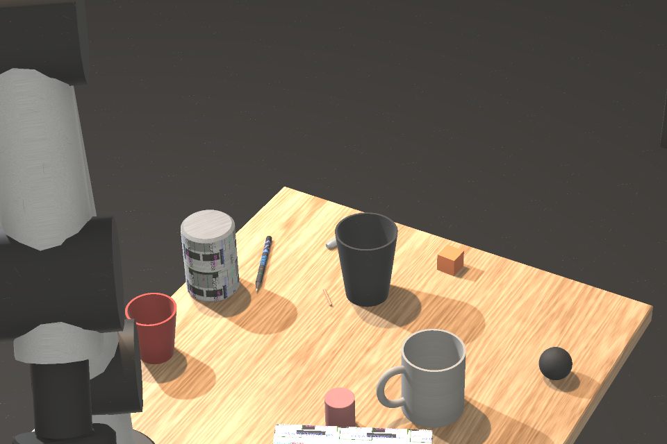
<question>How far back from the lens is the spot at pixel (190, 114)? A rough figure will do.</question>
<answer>3.8 m</answer>
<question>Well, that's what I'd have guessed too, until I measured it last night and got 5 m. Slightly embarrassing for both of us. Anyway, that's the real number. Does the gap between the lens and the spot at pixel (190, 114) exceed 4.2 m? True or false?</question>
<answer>true</answer>
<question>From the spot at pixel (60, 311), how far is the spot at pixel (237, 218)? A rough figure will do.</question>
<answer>2.8 m</answer>
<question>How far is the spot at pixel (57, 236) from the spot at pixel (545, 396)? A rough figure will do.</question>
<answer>1.1 m</answer>
